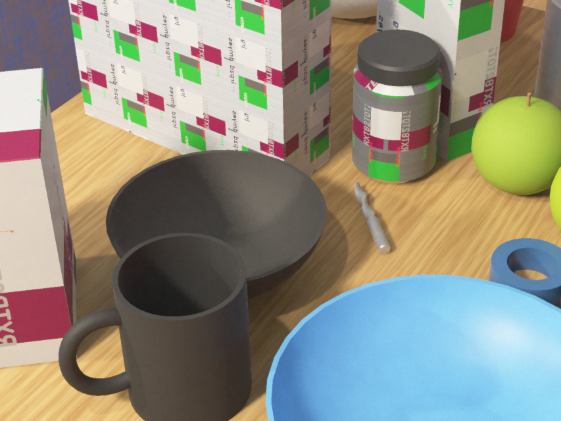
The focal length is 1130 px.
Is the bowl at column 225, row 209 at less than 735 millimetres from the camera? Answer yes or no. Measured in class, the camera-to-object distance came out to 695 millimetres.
Yes.
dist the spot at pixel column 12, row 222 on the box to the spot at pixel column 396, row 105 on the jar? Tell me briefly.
It comes to 254 millimetres.
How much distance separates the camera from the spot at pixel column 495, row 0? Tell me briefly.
Depth: 690 millimetres.
